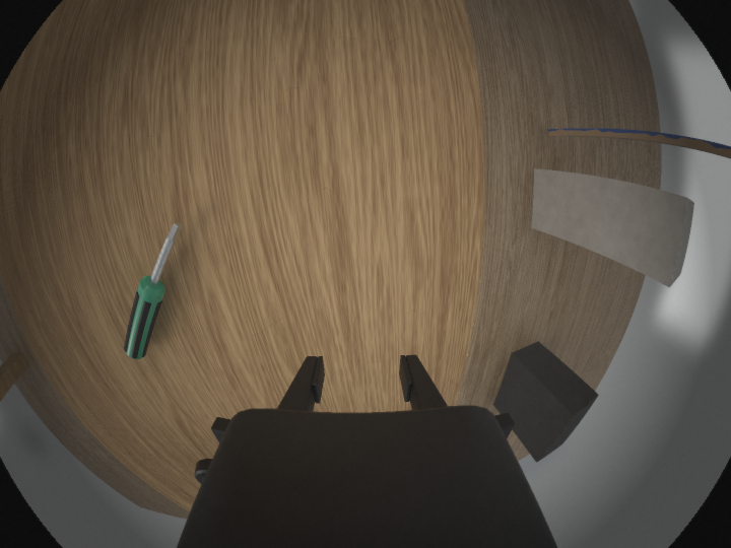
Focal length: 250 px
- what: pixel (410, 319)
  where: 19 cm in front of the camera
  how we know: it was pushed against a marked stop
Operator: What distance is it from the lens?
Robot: It's 19 cm away.
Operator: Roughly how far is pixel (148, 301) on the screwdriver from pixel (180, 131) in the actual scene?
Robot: I get 10.8 cm.
